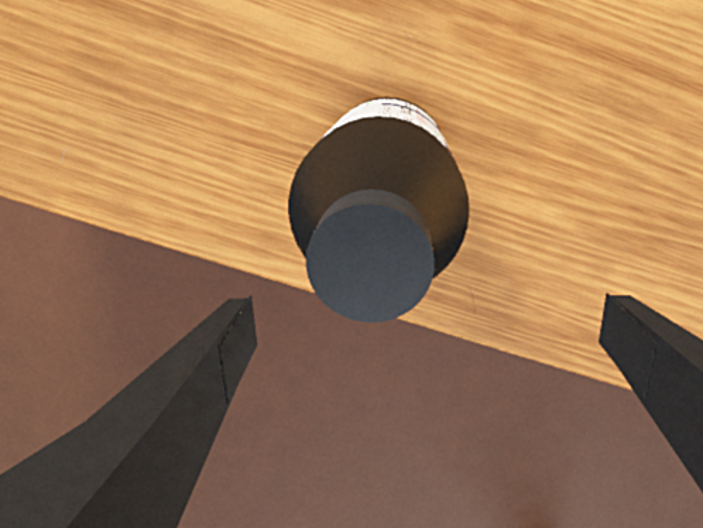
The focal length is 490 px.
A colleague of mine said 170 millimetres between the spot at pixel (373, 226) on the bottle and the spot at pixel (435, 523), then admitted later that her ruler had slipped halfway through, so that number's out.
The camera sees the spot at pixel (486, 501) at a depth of 1193 millimetres.
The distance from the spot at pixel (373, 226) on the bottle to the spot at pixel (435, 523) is 1320 millimetres.
